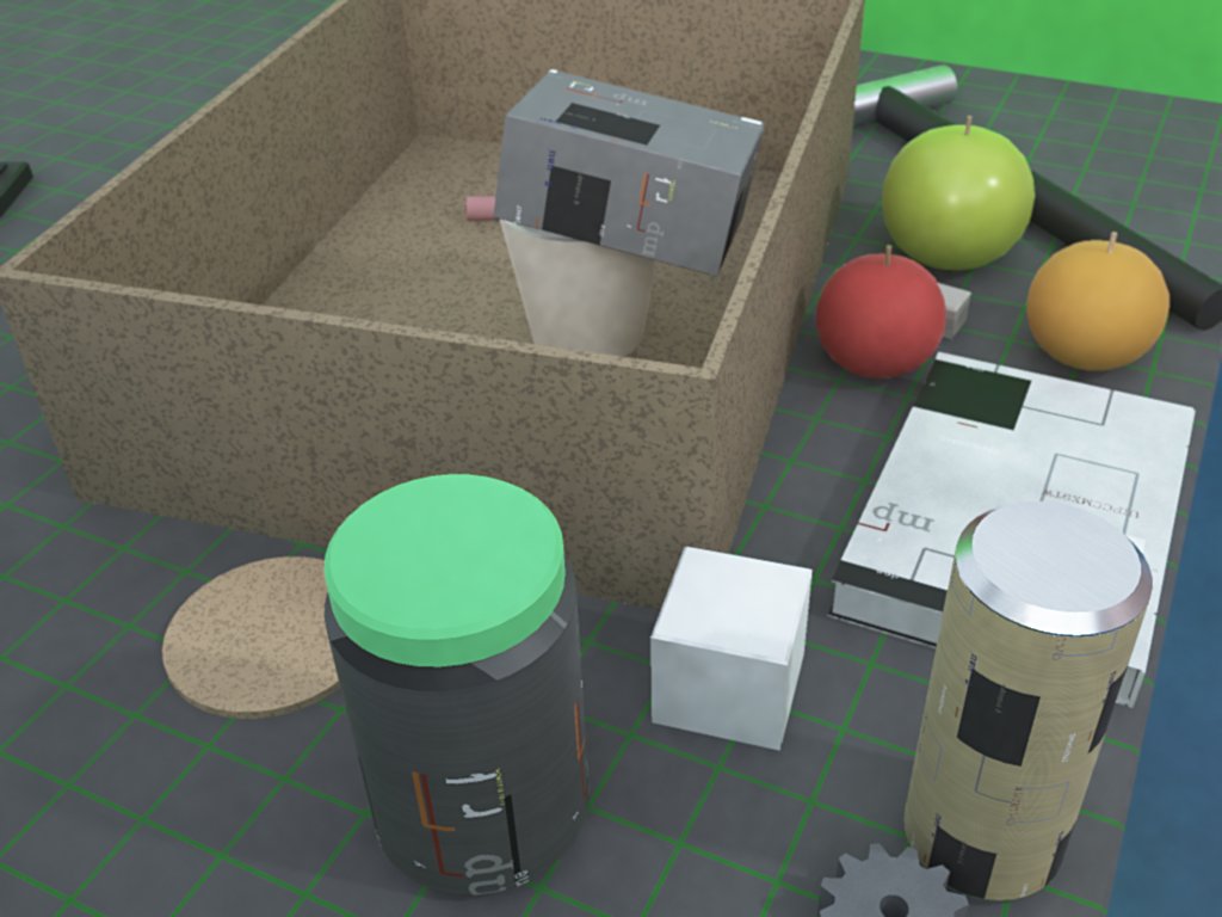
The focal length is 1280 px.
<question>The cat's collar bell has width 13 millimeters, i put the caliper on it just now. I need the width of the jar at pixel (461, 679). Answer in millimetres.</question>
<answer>72 millimeters</answer>
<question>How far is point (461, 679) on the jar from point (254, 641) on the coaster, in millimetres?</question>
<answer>187 millimeters</answer>
